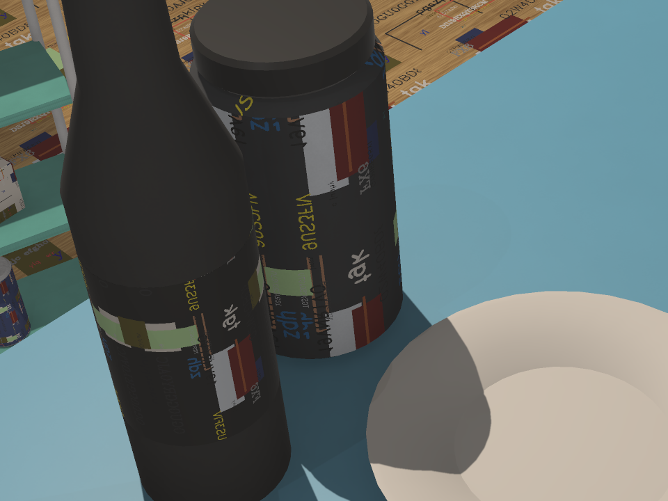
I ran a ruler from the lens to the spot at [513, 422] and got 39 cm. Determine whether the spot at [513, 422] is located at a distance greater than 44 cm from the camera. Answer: No
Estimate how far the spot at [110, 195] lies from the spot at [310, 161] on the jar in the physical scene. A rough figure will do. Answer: Straight line: 8 cm.
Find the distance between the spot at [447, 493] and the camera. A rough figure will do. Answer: Depth: 37 cm.
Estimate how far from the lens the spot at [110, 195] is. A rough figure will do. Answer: 31 cm.
